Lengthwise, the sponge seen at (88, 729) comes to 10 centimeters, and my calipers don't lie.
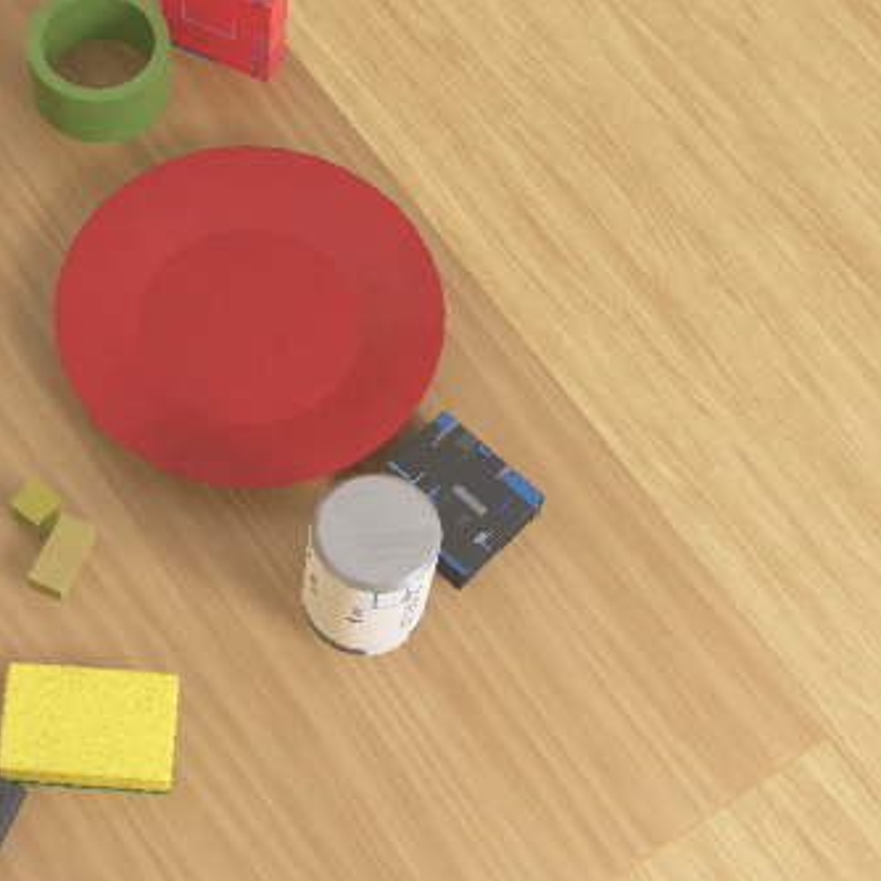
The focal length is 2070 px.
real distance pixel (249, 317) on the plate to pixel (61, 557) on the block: 21 centimeters
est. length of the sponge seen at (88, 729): 10 centimeters
